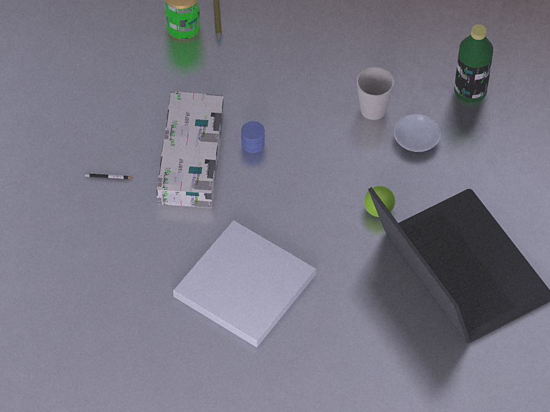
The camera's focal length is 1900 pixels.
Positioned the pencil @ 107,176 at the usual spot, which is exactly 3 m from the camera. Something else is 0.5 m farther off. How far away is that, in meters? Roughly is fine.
3.5
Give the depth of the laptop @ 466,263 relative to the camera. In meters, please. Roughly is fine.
2.9
